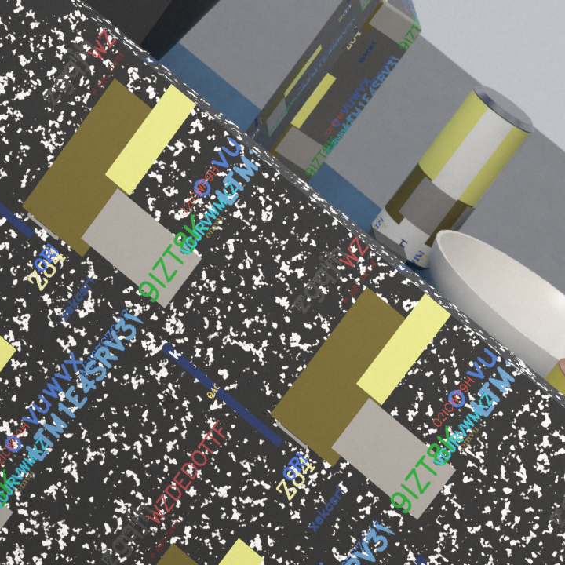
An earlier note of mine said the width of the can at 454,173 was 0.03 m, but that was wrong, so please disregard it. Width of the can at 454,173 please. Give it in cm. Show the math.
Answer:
Distance ~ 288.1 cm
Endpoints: (423, 156), (481, 200)
Span in the image = sqrt((481 - 423)**2 + (200 - 156)**2) = 73 px
Focal length ~ 4020 px
True span = distance * span in the image / focal length = 288.1 * 73 / 4020 = 5.2 cm
